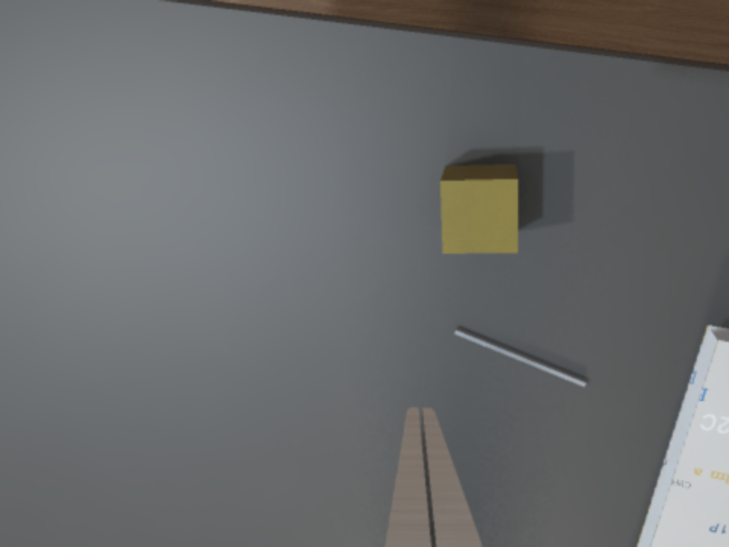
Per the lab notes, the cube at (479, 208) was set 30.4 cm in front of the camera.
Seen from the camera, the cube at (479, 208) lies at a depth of 30.4 cm.
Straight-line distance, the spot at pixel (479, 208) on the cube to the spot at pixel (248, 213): 11.8 cm.
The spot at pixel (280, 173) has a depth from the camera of 34.7 cm.
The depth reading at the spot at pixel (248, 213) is 35.7 cm.
